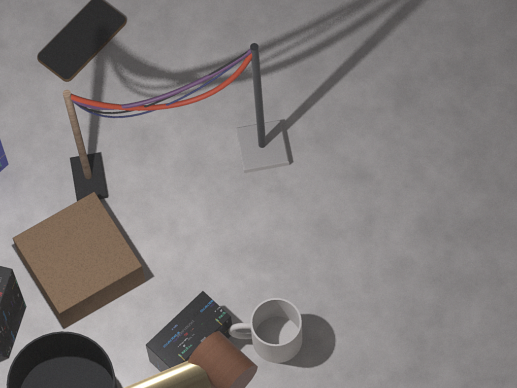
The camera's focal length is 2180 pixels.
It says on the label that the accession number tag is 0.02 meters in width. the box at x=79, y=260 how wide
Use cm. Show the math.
Distance ≈ 353.1 cm
Opposite edges: (37, 284), (122, 235)
Size in the image = sqrt((122 - 37)^2 + (284 - 235)^2) = 98 px
True size = distance * size in the image / focal length = 353.1 * 98 / 2180 = 15.9 cm
